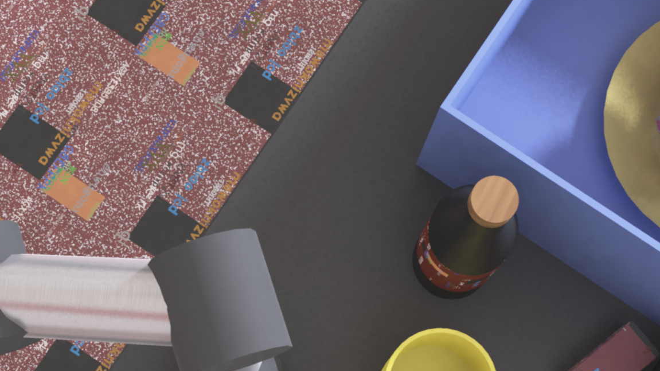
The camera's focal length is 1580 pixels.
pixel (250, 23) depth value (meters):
2.23
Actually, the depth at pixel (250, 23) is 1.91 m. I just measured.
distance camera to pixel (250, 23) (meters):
1.91
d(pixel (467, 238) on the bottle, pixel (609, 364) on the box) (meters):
0.17
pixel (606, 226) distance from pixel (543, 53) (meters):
0.19
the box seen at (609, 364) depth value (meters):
1
